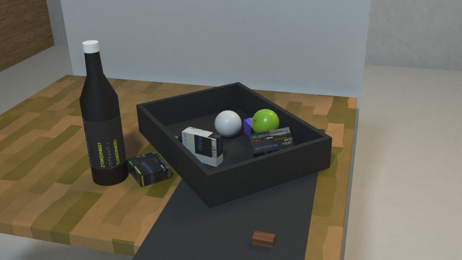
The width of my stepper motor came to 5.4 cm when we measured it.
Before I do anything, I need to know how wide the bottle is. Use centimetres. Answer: 7.4
